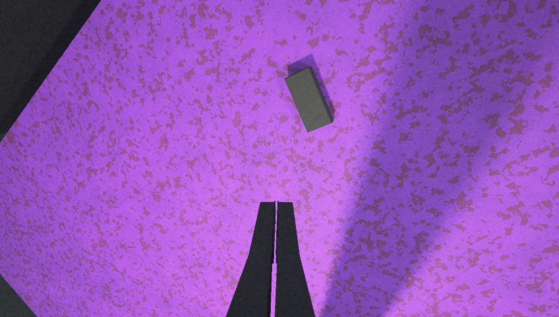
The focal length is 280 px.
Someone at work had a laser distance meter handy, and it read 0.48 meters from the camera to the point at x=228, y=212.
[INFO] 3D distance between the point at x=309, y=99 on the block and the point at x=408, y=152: 0.15 meters
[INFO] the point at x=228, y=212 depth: 0.48 meters
